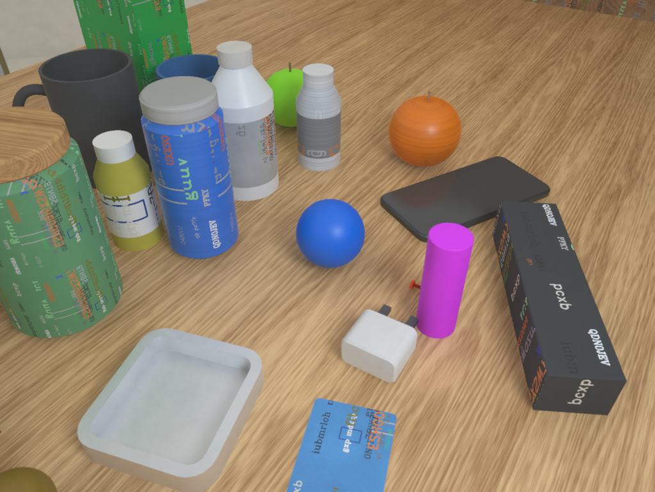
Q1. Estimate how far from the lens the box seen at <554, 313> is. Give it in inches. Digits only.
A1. 14.7

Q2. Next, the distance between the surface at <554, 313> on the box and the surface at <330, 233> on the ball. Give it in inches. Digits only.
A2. 6.7

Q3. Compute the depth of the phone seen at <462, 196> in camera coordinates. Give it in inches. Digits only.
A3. 21

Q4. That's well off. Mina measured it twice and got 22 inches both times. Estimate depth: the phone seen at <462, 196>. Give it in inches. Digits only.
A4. 22

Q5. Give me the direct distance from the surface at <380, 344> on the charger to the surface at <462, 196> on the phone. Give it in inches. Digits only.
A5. 9.1

